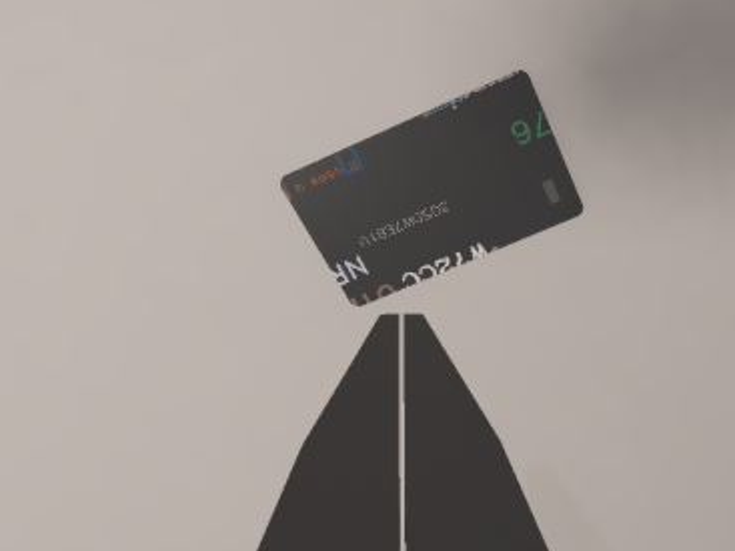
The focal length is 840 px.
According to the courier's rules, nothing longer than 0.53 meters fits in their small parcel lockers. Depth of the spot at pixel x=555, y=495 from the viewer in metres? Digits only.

0.334

